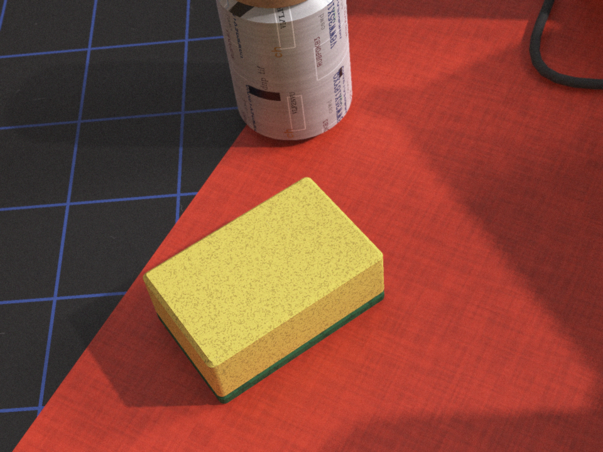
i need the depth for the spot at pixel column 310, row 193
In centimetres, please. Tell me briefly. Approximately 45.7 cm.
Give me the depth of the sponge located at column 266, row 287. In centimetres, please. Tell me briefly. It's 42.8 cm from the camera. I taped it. Using the given value, 42.8 cm.
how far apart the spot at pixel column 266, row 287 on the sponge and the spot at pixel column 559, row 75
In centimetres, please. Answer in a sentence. It comes to 21.7 cm.
